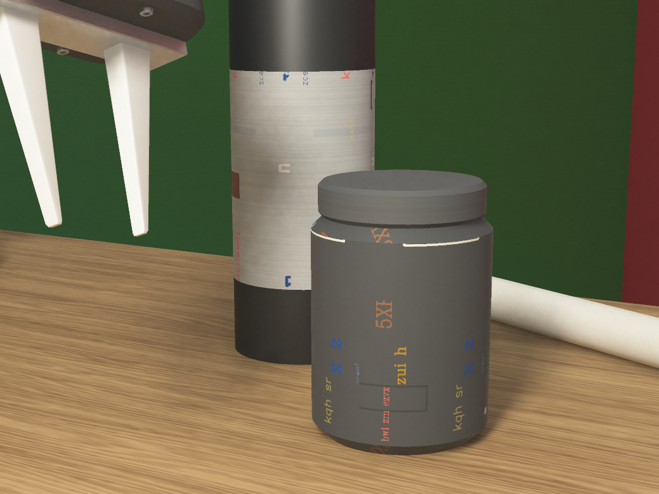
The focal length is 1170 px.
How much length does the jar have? Around 12.2 centimetres
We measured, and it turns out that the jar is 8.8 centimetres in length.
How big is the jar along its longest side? 8.8 centimetres
